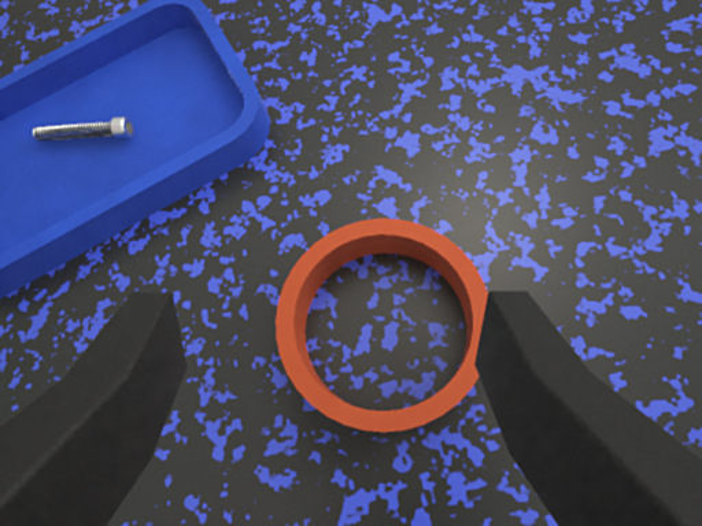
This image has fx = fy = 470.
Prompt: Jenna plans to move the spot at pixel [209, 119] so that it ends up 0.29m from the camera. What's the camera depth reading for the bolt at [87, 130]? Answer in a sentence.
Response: Relative to the camera, the bolt at [87, 130] sits at a depth of 0.27m.

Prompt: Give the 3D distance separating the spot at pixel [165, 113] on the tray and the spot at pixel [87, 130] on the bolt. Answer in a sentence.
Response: The vector from the spot at pixel [165, 113] on the tray to the spot at pixel [87, 130] on the bolt has a length of 0.04m.

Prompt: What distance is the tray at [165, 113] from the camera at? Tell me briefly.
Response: The camera depth at the tray at [165, 113] is 0.28m.

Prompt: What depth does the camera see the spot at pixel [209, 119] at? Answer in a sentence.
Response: The z-distance from the camera to the spot at pixel [209, 119] is 0.27m.

